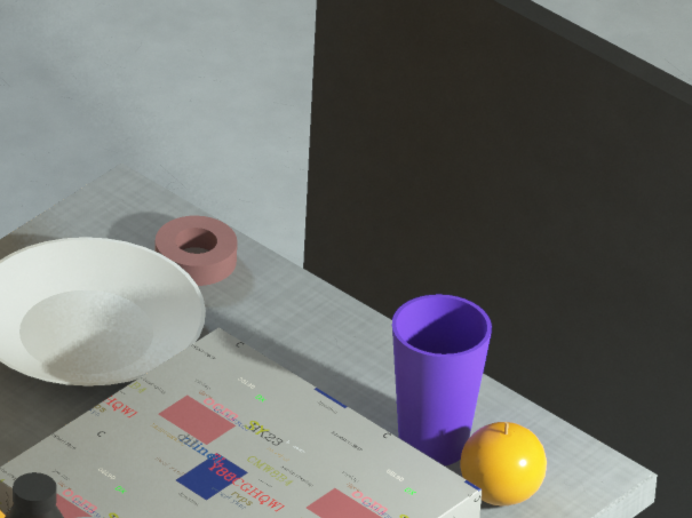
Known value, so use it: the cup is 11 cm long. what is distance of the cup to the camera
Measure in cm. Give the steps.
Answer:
Physical span = 11.0 cm, as given
Edge pixels: (417, 448), (447, 295)
Apparent span = √((447 − 417)² + (448 − 295)²) = 156 px
Focal length ≈ 5460 px
Depth = focal length × physical span ÷ apparent span = 5460 × 11.0 ÷ 156 = 385.0 cm
